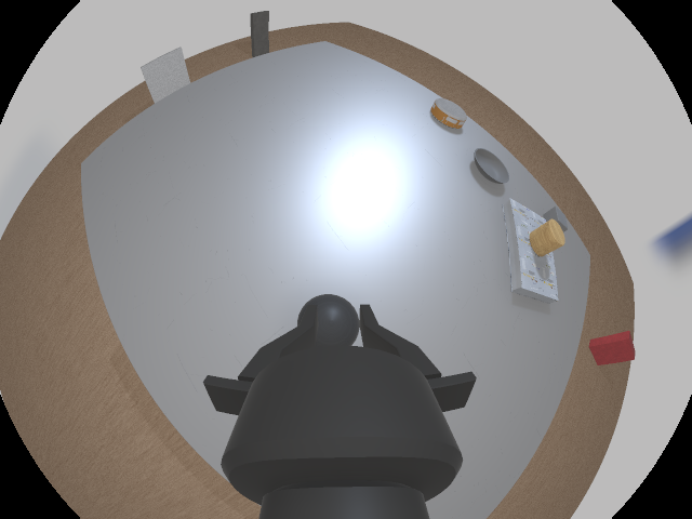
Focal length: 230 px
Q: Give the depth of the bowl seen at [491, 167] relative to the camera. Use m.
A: 0.397 metres
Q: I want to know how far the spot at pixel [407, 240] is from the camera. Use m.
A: 0.298 metres
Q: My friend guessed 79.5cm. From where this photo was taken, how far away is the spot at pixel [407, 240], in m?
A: 0.298 metres
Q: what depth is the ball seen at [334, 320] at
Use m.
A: 0.189 metres
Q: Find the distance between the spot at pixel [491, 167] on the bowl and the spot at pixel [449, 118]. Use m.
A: 0.14 metres
